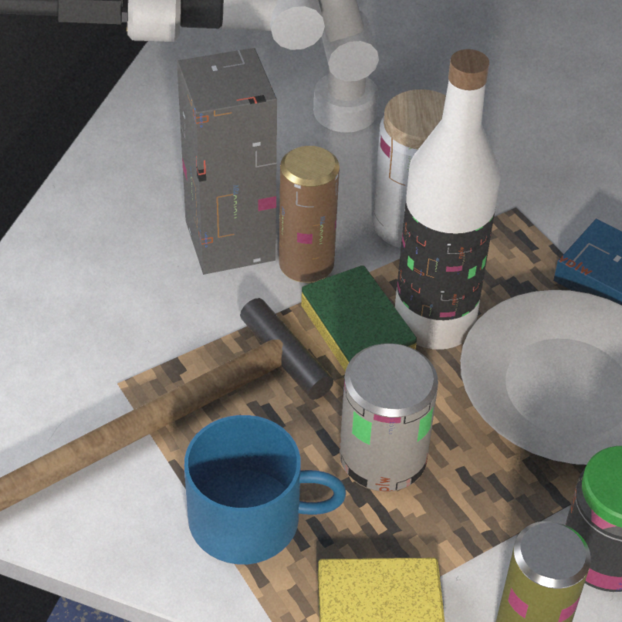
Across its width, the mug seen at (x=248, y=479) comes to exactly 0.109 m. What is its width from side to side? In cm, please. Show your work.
Real size = 10.9 cm, as given
There's nothing to calculate: the width is 10.9 cm.
